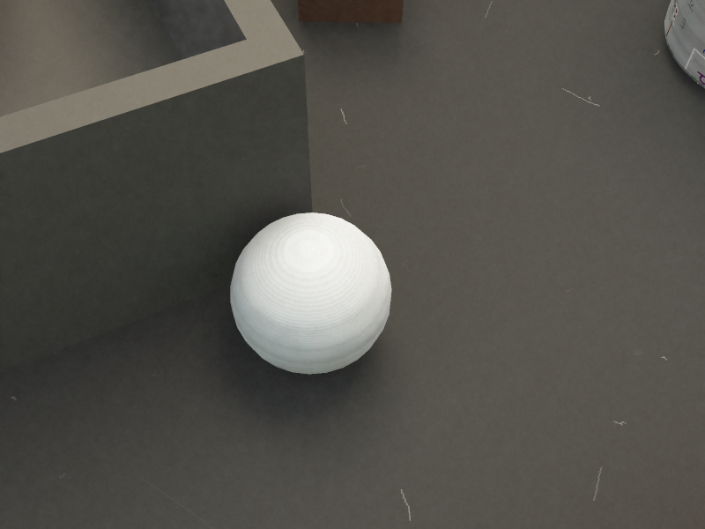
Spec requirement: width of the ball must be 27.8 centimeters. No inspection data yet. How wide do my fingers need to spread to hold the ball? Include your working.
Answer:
Depth ≈ 20.4 cm
Endpoints: (250, 242), (371, 345)
Apparent size = √((371 − 250)² + (345 − 242)²) = 159 px
Focal length ≈ 860 px
True size = depth × apparent size / focal length = 20.4 × 159 / 860 = 3.8 cm
